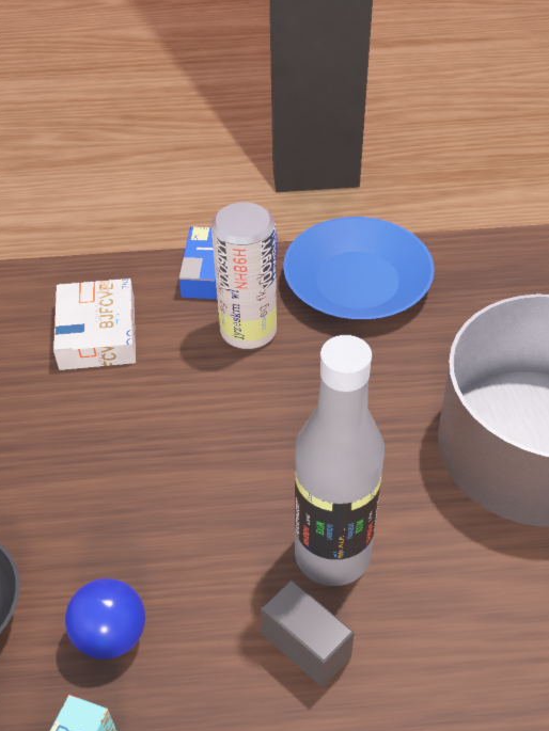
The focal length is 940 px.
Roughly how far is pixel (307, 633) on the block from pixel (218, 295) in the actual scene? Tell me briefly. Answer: Measured in 3D, the distance from pixel (307, 633) on the block to pixel (218, 295) is 329mm.
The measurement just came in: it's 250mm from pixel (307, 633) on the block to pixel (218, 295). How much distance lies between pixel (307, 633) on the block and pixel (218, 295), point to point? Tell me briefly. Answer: Going straight from pixel (307, 633) on the block to pixel (218, 295) covers 250mm.
